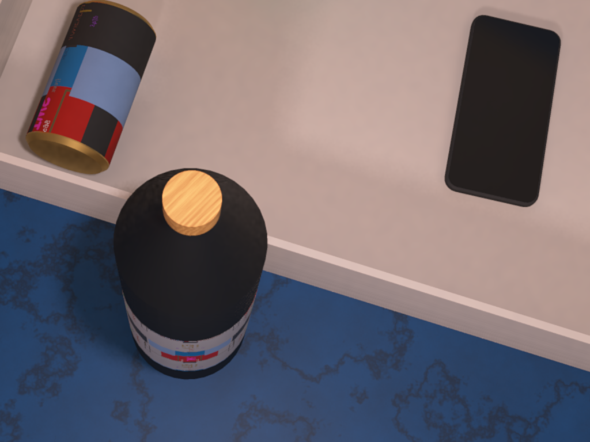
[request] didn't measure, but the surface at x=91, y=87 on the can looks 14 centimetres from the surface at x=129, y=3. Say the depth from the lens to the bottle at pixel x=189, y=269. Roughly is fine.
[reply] 61 centimetres
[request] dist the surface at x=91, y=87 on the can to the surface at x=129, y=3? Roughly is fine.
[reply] 13 centimetres
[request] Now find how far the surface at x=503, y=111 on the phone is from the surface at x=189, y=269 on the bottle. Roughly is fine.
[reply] 41 centimetres
